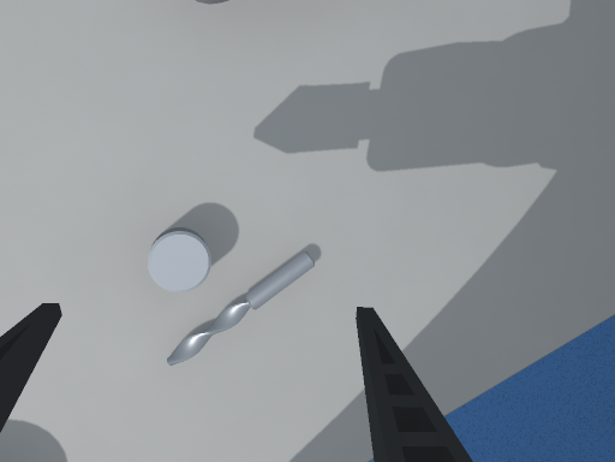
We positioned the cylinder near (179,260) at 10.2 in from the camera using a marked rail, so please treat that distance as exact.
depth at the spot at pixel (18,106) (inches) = 10.2
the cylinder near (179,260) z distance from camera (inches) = 10.2
